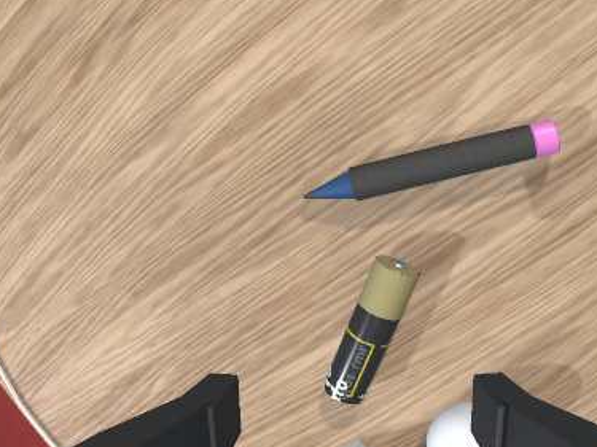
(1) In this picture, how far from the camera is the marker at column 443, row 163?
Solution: Approx. 200 mm.
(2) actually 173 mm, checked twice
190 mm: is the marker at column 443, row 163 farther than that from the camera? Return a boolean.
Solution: False
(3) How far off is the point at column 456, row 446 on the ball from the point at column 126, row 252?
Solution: Approx. 164 mm.
